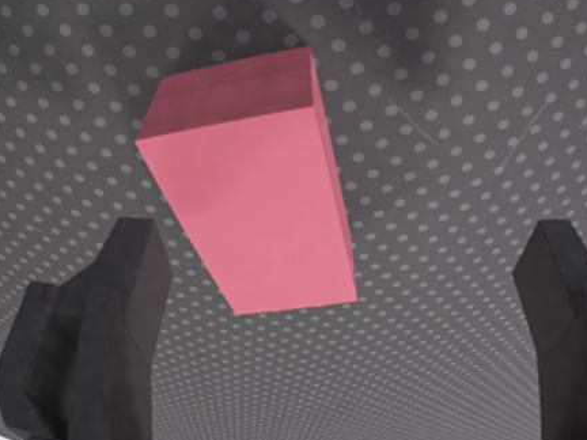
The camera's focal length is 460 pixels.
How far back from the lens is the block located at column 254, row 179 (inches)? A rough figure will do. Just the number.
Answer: 4
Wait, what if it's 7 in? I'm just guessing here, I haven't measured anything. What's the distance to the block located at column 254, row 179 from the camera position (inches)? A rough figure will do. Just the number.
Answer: 4
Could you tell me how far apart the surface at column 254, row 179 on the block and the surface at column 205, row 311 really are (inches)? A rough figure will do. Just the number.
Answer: 5
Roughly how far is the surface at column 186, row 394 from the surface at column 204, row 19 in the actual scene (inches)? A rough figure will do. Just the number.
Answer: 10
